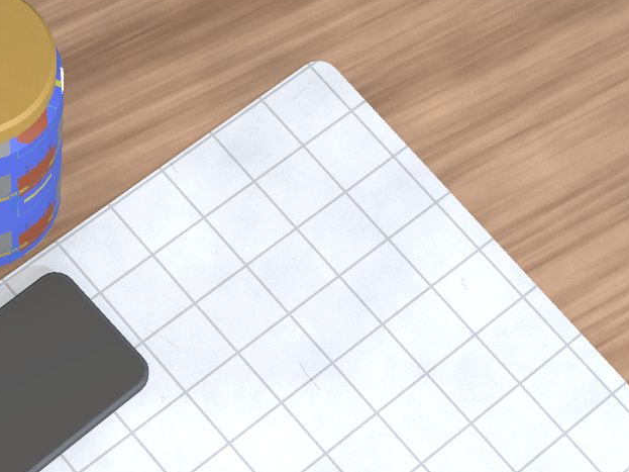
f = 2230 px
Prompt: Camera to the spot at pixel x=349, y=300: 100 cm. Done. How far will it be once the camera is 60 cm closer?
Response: That comes to 40 cm.

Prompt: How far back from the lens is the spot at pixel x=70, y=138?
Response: The depth is 101.8 cm.

